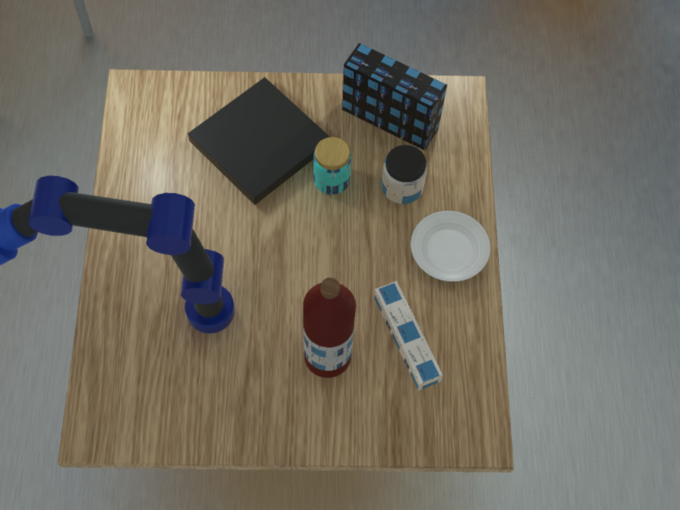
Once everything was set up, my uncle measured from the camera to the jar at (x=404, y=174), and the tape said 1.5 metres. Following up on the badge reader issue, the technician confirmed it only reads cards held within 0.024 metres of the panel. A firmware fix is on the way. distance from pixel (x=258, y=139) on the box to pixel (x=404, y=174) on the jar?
Around 0.25 metres.

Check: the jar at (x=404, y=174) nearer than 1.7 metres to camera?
Yes.

